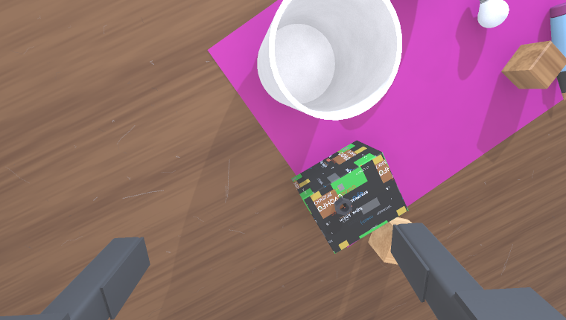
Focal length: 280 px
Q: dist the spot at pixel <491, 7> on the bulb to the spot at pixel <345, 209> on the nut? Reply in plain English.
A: It's about 22.6 cm.
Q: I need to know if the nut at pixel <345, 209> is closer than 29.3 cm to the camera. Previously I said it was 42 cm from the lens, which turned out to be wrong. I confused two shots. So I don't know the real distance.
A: Yes.
